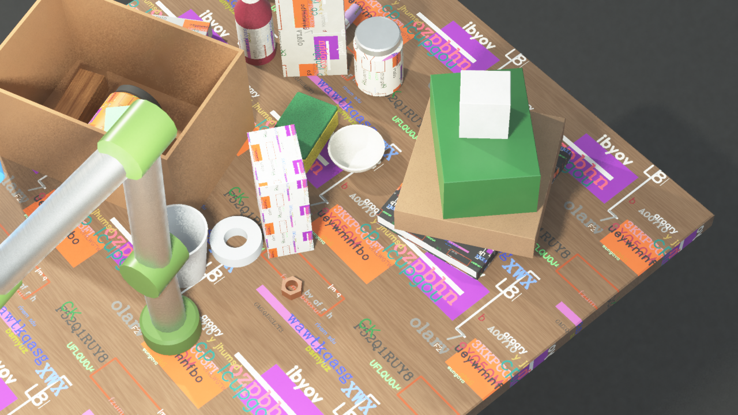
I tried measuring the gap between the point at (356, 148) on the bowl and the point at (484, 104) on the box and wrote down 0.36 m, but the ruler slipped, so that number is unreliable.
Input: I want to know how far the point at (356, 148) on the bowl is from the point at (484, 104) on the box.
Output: 0.29 m or so.
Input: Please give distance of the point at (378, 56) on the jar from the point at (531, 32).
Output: Somewhere around 0.99 m.
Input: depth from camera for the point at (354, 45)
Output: 2.17 m.
